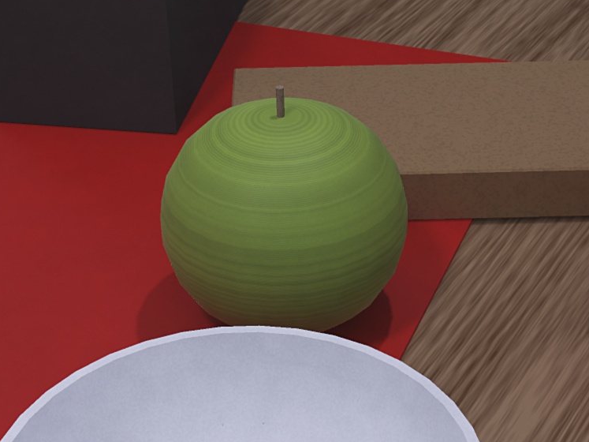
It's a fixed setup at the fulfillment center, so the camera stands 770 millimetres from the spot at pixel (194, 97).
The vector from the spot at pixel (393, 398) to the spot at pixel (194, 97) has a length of 327 millimetres.
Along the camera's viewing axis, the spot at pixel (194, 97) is 770 millimetres out.
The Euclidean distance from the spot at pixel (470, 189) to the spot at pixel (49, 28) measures 235 millimetres.
